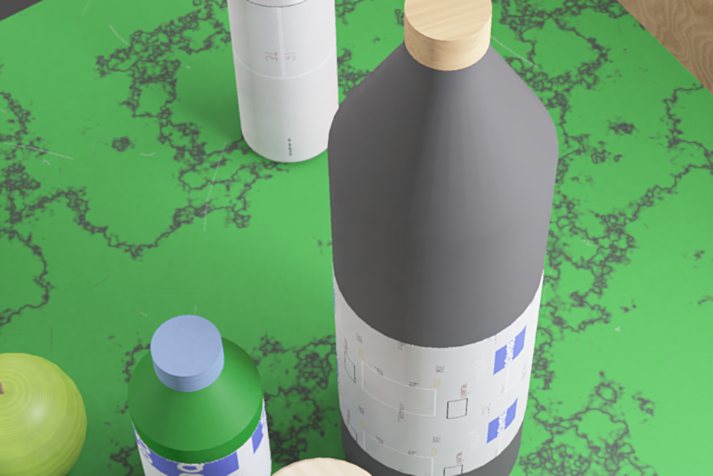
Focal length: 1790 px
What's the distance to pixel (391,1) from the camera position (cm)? 103
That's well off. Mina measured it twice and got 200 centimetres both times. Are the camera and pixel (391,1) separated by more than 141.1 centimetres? Yes.
